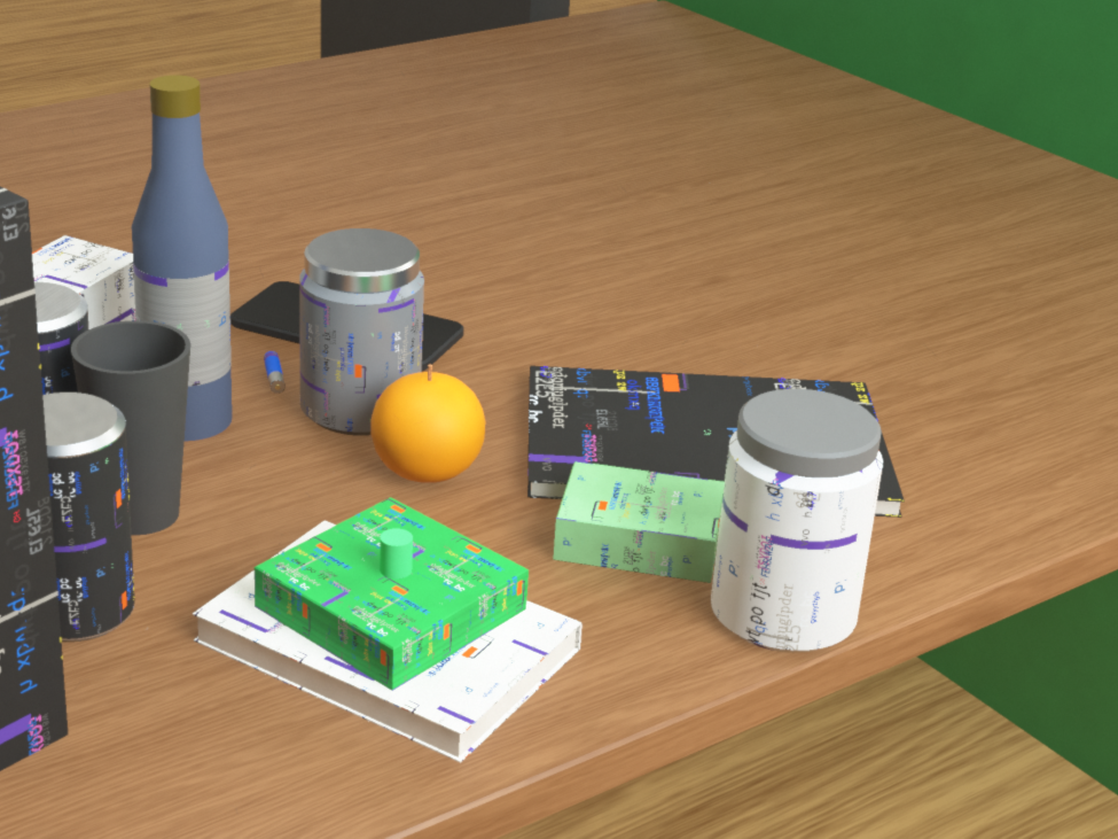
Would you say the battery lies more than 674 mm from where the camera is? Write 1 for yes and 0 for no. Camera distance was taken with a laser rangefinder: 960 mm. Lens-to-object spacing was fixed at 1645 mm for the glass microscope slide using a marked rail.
1
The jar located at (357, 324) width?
59 mm
